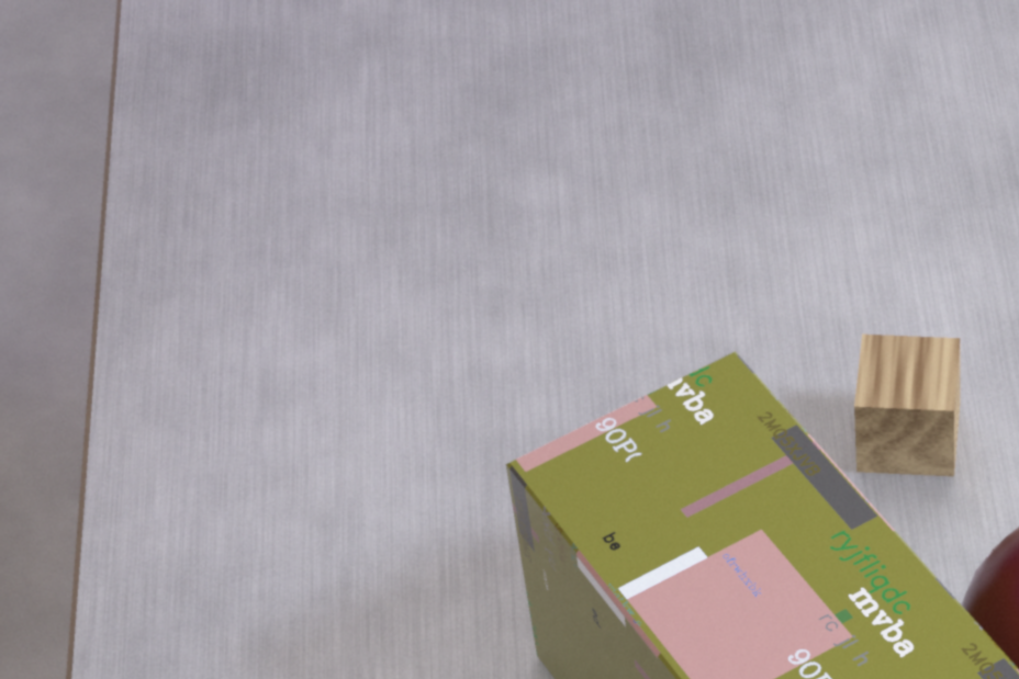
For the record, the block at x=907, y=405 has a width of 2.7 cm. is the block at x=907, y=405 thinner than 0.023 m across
No
